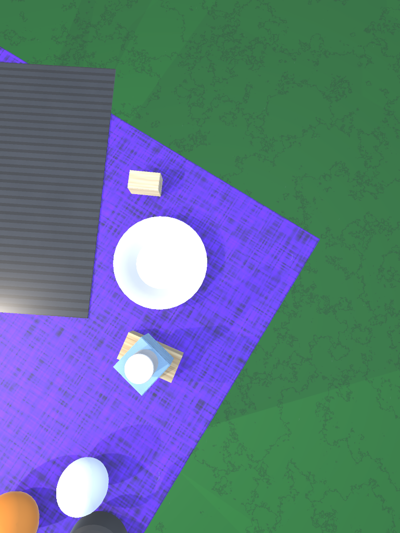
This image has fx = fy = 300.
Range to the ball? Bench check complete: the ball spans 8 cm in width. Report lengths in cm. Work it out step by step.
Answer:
Actual size = 8.0 cm (your figure)
Edge pixels: (60, 476), (104, 498)
Size in the image = √((104 − 60)² + (498 − 476)²) = 49 px
Depth = focal length × actual size / size in the image = 300 × 8.0 / 49 = 49.0 cm
